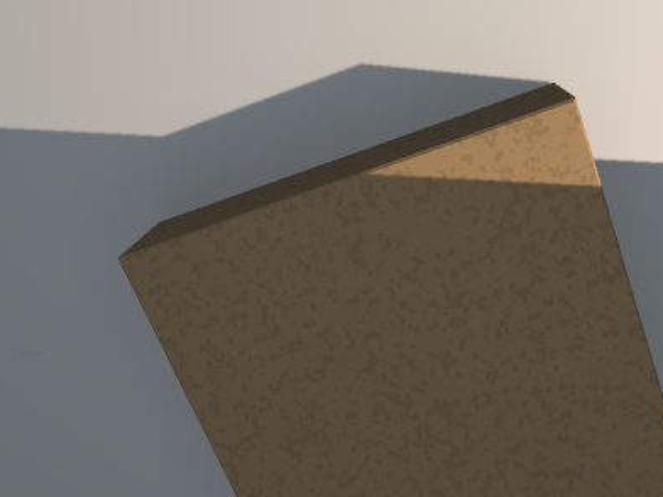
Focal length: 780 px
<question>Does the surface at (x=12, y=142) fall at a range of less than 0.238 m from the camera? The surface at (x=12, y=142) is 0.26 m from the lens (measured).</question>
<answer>no</answer>
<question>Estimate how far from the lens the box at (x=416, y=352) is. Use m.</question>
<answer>0.226 m</answer>
